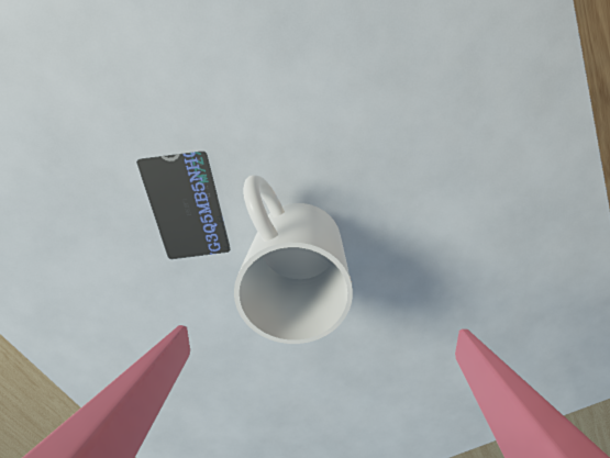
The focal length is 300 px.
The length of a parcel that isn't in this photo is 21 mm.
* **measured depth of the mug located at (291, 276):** 270 mm
